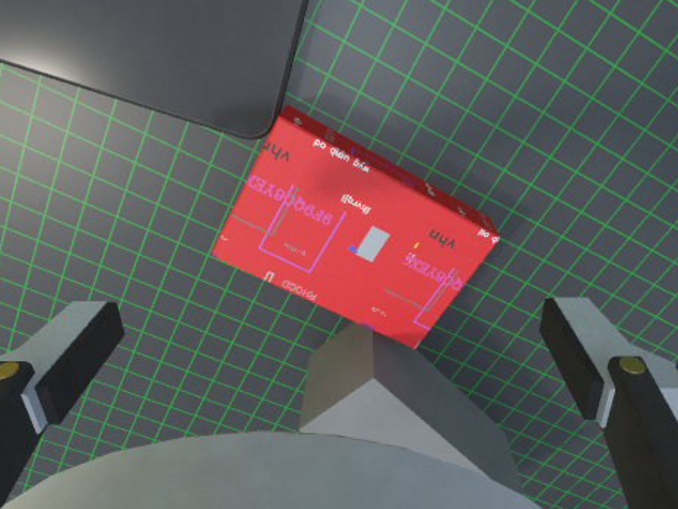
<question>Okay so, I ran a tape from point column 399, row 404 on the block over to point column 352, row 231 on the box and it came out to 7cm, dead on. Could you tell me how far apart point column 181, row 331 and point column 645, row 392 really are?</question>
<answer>Straight line: 20cm.</answer>
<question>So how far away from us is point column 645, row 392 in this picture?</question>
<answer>The depth is 8.7cm.</answer>
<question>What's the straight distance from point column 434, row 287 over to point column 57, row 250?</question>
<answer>I get 16.1cm.</answer>
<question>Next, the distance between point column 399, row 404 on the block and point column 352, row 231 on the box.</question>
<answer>According to the information above, 7cm.</answer>
